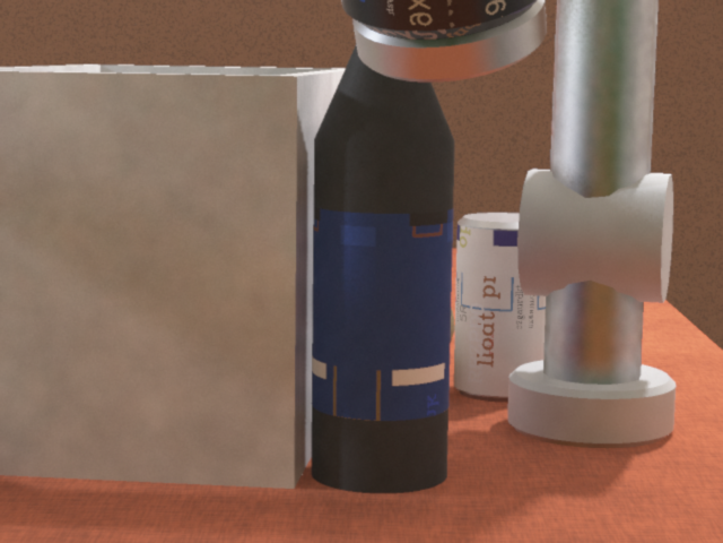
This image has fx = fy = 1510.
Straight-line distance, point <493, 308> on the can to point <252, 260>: 10.1 inches.
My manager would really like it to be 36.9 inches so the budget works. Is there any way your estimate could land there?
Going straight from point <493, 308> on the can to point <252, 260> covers 10.1 inches.
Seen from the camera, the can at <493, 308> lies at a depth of 39.6 inches.
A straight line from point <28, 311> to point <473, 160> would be 101.2 inches long.
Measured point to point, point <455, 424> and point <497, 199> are 95.2 inches apart.
